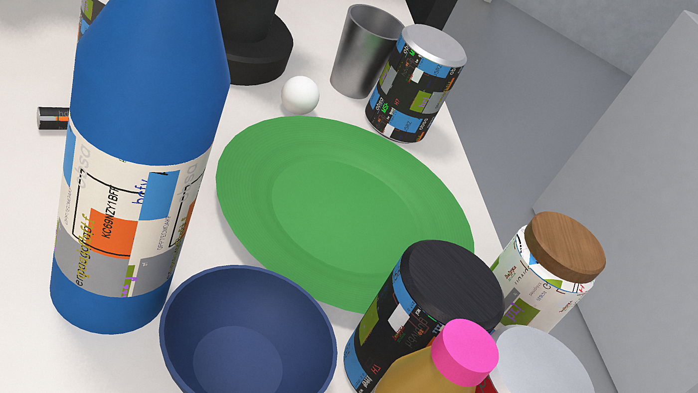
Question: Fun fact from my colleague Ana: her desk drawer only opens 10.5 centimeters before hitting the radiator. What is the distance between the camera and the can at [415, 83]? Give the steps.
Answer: Actual size ≈ 7.1 cm
Opposite edges: (384, 69), (444, 99)
Size in the image = sqrt((444 - 384)^2 + (99 - 69)^2) = 67 px
Focal length ≈ 640 px
Distance from the camera = focal length * actual size / size in the image = 640 * 7.1 / 67 = 67.8 cm
